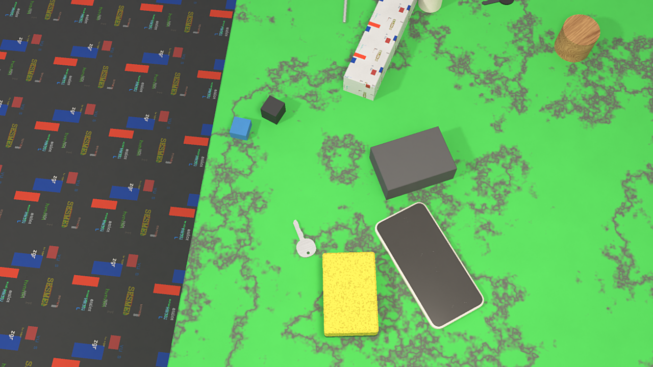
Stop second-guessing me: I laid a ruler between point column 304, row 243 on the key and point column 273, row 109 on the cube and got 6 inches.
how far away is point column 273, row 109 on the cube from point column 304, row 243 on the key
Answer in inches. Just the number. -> 6
